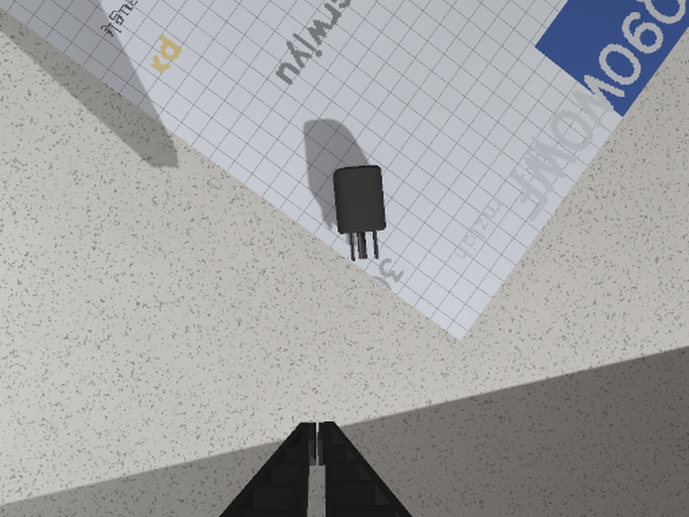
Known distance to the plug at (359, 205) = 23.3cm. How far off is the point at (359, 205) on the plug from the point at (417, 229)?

Roughly 4.8cm.

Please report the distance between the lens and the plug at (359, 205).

23.3cm.

